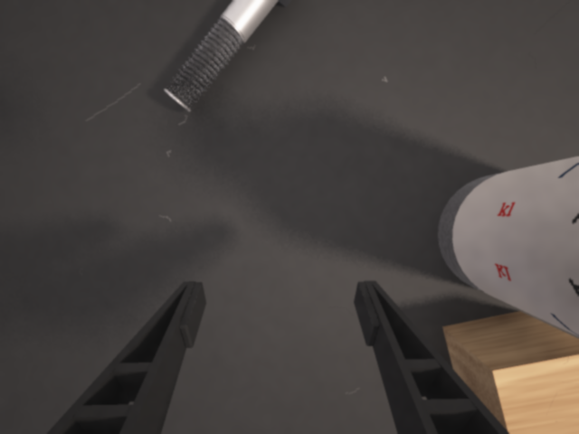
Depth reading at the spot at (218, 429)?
Depth: 15.3 cm.
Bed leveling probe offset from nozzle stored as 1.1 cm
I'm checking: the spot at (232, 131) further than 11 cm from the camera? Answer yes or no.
Yes
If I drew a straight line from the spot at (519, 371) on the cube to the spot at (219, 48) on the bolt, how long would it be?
Just about 18.9 cm.
